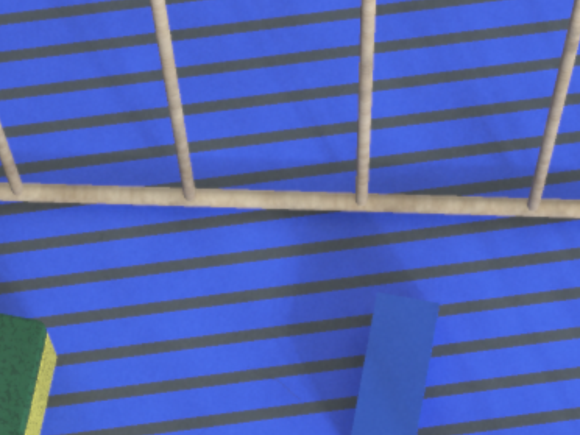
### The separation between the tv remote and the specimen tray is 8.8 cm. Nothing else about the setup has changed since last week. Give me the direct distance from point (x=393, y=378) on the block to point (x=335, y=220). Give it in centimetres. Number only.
5.6

